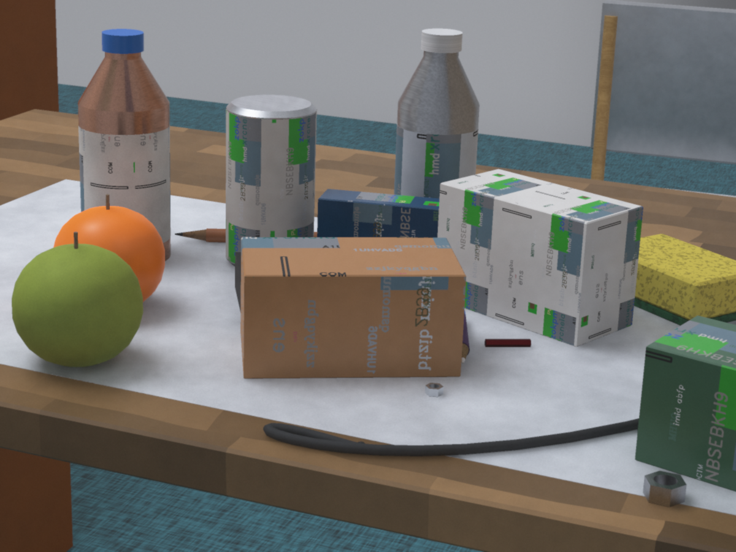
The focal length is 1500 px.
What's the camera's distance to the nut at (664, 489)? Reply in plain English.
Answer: Close to 0.77 meters.
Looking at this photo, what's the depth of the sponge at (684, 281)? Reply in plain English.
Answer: Estimated at 1.02 meters.
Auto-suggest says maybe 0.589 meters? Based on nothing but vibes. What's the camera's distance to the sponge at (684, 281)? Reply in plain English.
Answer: The sponge at (684, 281) sits about 1.02 meters away.
